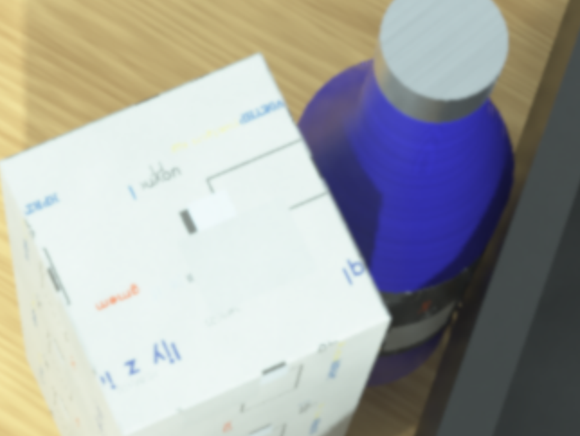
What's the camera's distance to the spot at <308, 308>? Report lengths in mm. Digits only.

619

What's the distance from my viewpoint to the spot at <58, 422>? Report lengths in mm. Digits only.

797

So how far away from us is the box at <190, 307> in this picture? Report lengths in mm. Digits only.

617

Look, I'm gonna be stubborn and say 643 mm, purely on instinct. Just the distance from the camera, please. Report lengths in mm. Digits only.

617

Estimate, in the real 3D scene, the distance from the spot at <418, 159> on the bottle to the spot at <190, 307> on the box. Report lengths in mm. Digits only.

72

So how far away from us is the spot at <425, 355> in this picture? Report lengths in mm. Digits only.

812

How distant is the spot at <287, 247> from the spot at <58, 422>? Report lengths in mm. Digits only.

196

